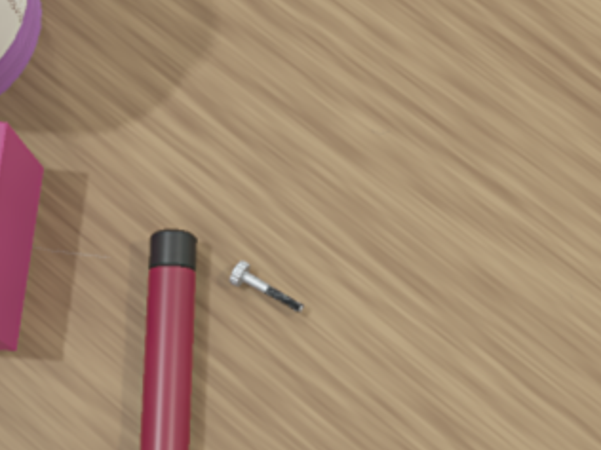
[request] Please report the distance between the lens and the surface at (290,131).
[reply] Somewhere near 0.368 meters.
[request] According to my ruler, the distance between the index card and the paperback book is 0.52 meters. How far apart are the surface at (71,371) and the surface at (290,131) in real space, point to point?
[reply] Looks like 0.092 meters.
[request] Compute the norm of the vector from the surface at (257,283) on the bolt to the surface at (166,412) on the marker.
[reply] 0.044 meters or so.
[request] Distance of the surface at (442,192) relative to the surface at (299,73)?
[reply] Around 0.056 meters, point to point.
